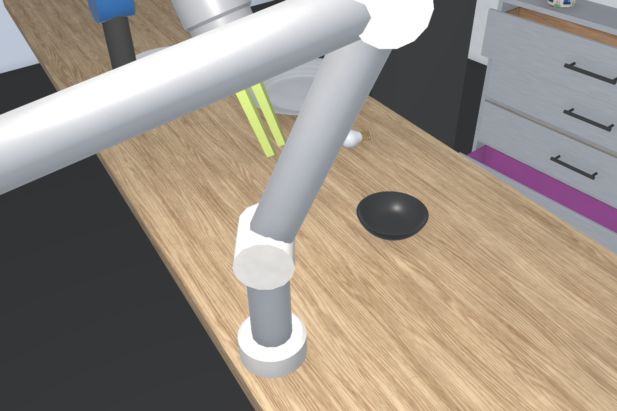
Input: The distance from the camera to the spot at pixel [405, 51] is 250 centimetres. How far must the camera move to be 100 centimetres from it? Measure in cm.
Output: 150 centimetres
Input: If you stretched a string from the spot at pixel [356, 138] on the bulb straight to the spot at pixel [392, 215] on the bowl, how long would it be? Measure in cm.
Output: 23 centimetres
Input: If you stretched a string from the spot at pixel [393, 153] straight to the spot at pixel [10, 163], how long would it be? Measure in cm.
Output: 86.1 centimetres
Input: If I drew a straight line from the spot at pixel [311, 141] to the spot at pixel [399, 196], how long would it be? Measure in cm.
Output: 48 centimetres
